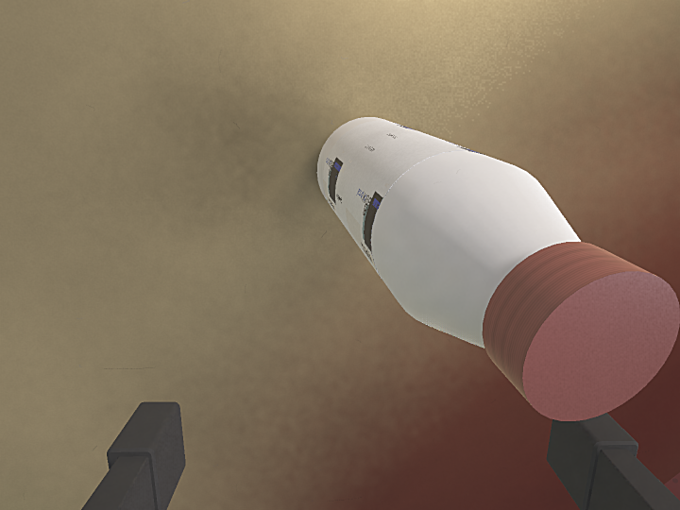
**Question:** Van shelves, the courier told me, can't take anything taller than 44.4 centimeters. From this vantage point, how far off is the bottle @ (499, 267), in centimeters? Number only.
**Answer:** 8.4

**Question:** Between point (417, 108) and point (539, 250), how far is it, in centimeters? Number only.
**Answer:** 13.6

